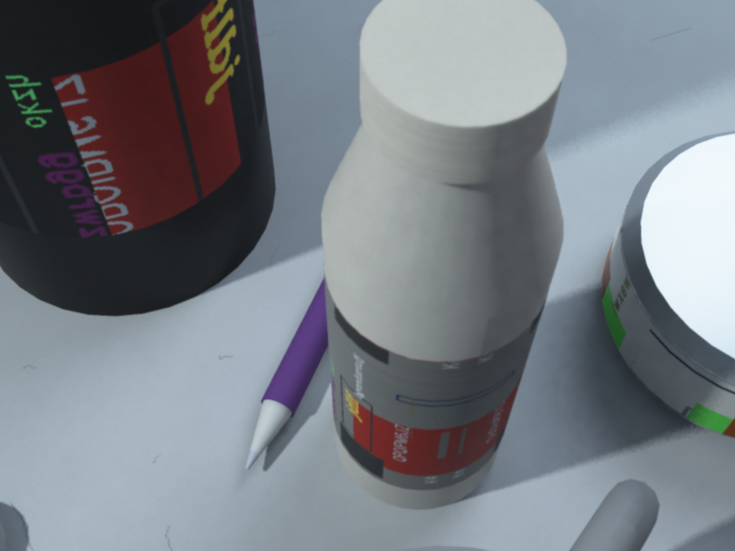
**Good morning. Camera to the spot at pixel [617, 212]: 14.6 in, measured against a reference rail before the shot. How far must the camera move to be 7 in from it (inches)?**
7.6 in.

